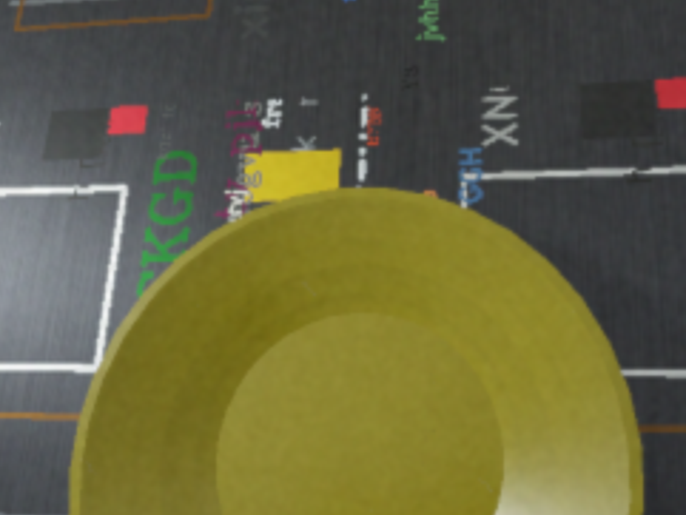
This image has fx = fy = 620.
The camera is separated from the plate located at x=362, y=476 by 16.7 cm.
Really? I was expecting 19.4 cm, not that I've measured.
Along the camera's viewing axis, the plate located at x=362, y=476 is 16.7 cm out.
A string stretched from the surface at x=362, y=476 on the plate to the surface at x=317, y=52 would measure 13.8 cm.
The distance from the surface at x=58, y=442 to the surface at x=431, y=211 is 13.1 cm.
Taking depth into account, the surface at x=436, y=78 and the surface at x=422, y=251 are 6.5 cm apart.
